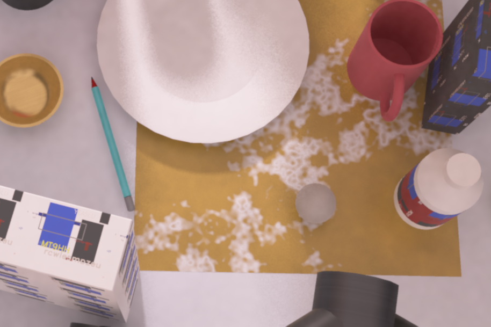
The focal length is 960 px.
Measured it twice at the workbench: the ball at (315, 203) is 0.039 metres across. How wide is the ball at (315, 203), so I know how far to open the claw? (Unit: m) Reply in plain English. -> The true width of the ball at (315, 203) is 0.039 metres.
